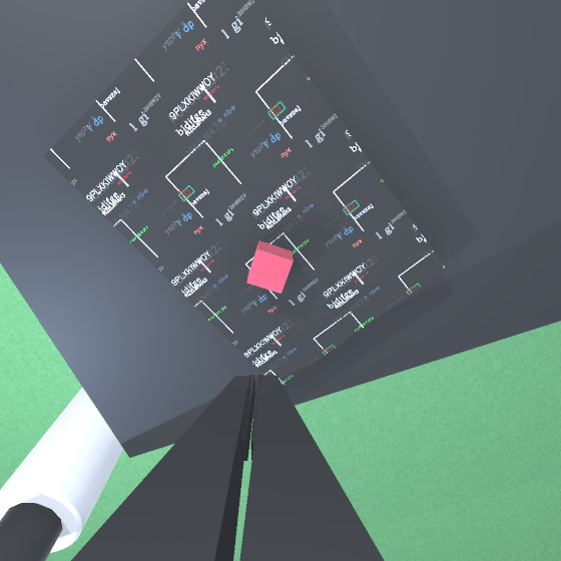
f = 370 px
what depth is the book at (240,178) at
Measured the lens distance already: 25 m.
It looks closer to 25.4 centimeters, so I'd double-check that 25 m.
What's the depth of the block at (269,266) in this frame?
About 24.9 centimeters.
